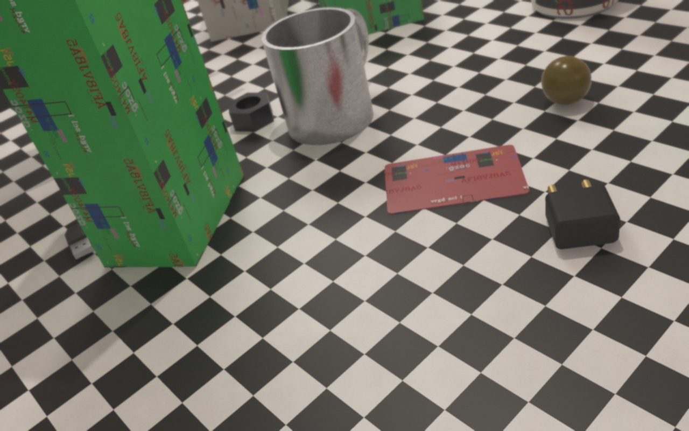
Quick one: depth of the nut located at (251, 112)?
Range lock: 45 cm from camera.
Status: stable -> 45 cm
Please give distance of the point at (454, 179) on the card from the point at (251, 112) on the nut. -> 16 cm
